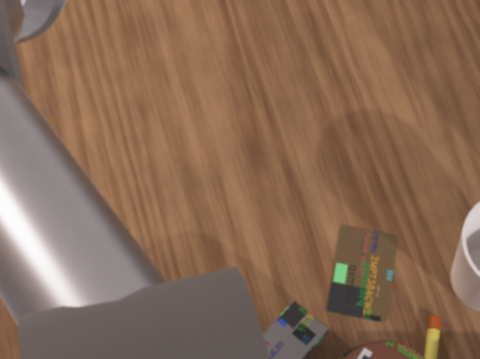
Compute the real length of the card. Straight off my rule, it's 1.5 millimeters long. 1.5 millimeters can't be right. It looks like about 85 millimeters.
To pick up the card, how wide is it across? 53 millimeters
